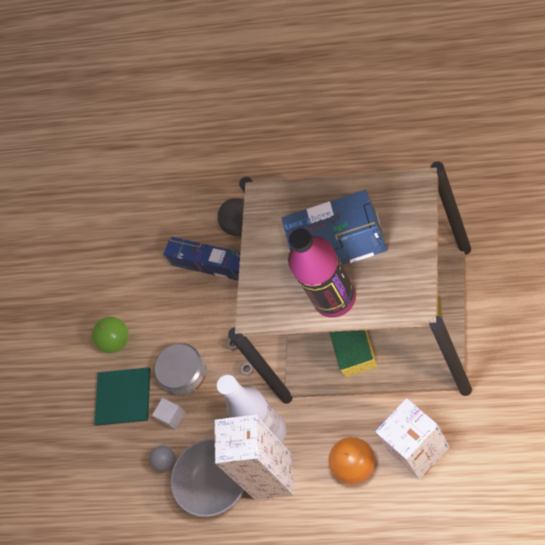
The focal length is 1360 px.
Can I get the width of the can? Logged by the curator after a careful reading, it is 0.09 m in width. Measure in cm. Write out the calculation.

Real size ~ 9.0 cm (your figure)
So the width is 9.0 cm.
